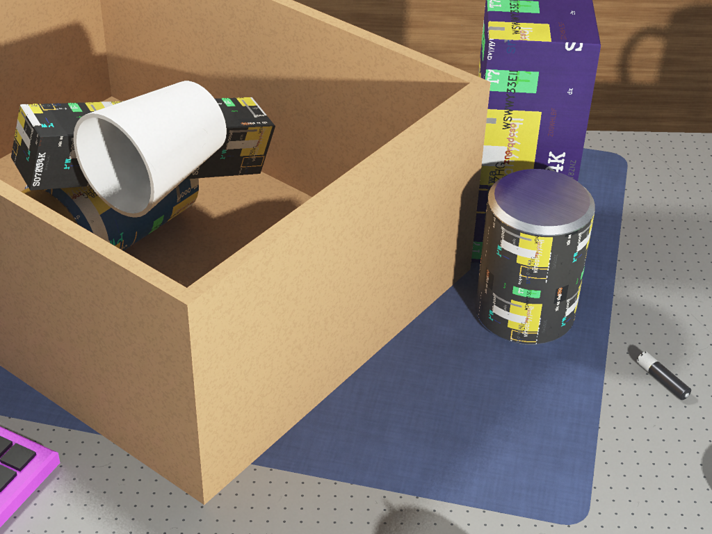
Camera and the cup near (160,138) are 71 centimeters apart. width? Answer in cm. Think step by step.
Depth = 71.0 cm, as given
Edges: (117, 103), (184, 178)
Size in pixels = √((184 − 117)² + (178 − 103)²) = 101 px
Focal length ≈ 1250 px
Physical size = depth × size in pixels ÷ focal length = 71.0 × 101 ÷ 1250 = 5.7 cm
